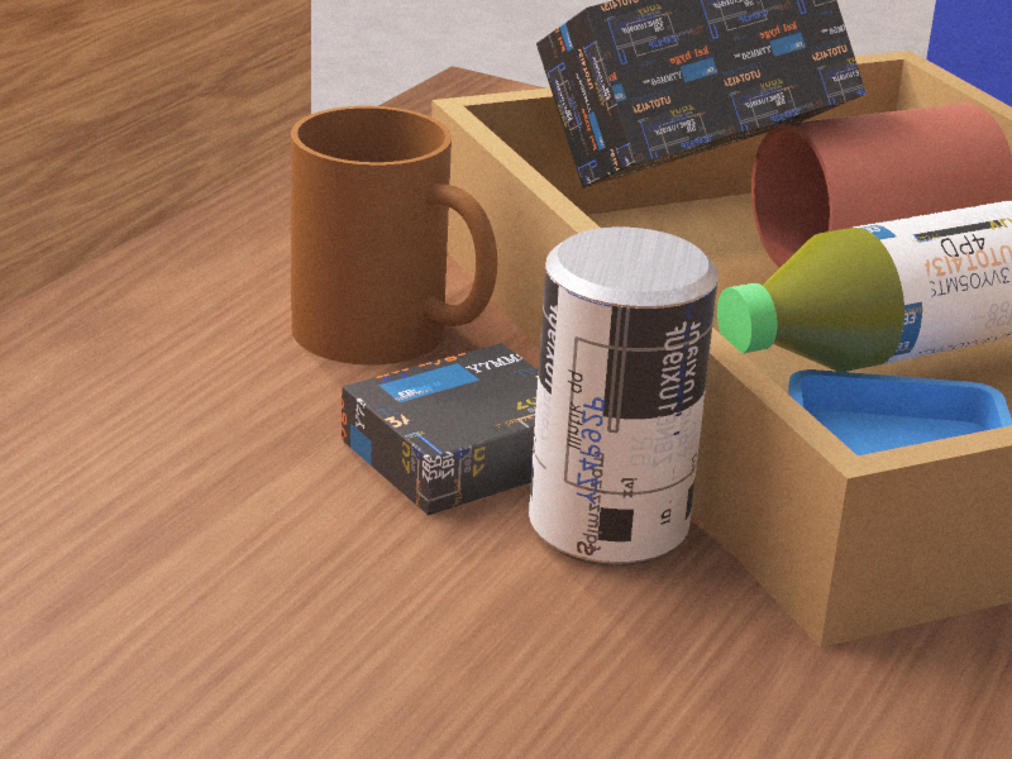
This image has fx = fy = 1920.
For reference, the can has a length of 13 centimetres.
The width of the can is 6 centimetres.
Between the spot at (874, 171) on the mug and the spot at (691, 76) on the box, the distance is 11 centimetres.
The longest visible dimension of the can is 13 centimetres.
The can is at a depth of 70 centimetres.
